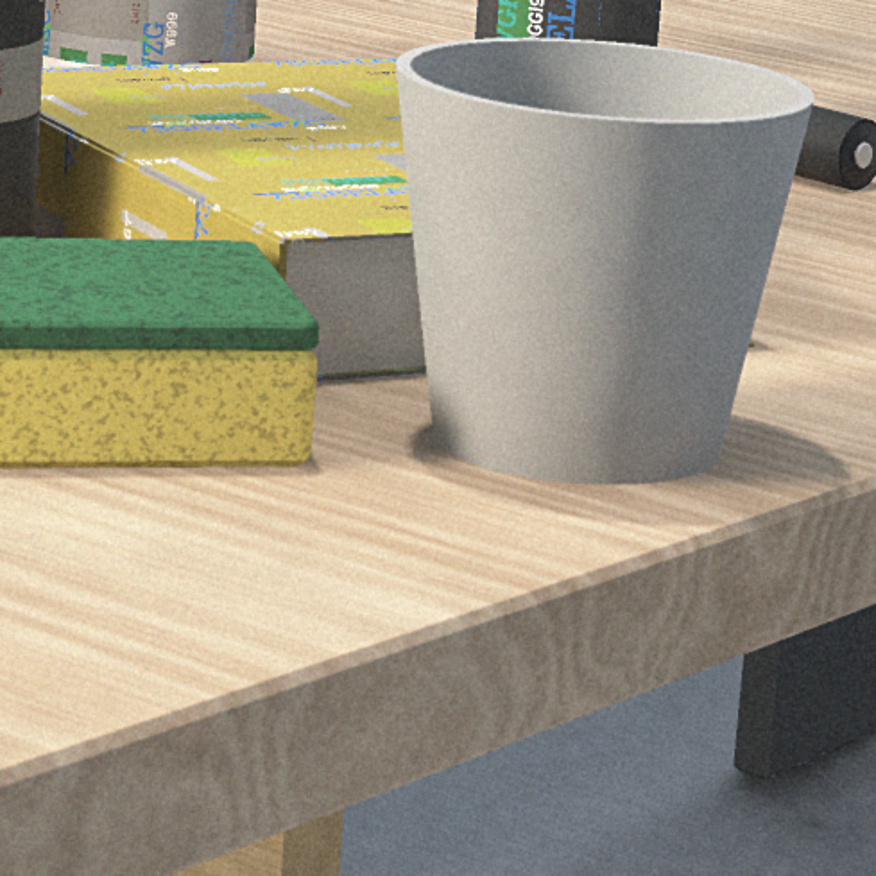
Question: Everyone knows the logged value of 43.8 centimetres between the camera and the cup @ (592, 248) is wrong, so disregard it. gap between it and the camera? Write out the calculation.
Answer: Real size ≈ 7.3 cm
Edge pixels: (415, 251), (767, 273)
Size in pixels = √((767 - 415)² + (273 - 251)²) = 353 px
Focal length ≈ 3950 px
Depth = focal length × real size / size in pixels = 3950 × 7.3 / 353 = 81.7 cm
